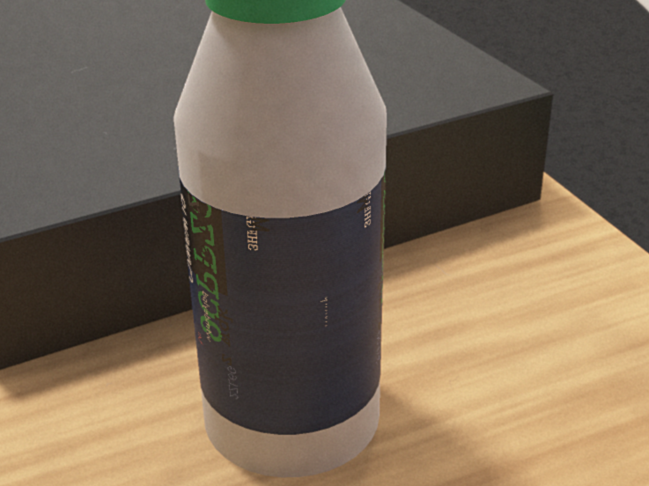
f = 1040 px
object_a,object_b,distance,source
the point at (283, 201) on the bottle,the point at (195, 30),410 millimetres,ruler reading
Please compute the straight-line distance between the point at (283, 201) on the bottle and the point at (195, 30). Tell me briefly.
Based on your figure, 410 millimetres.
